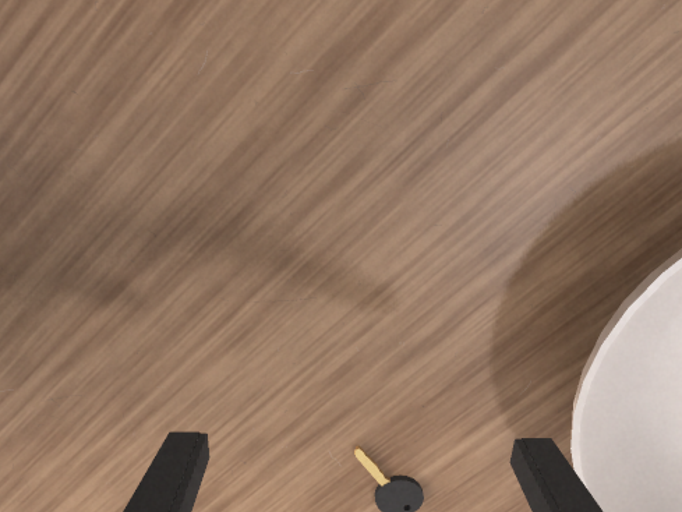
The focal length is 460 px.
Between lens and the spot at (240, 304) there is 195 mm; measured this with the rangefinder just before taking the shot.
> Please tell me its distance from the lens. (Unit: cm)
It's 19.5cm away.
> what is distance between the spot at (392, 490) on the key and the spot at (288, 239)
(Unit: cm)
It comes to 13.9cm.
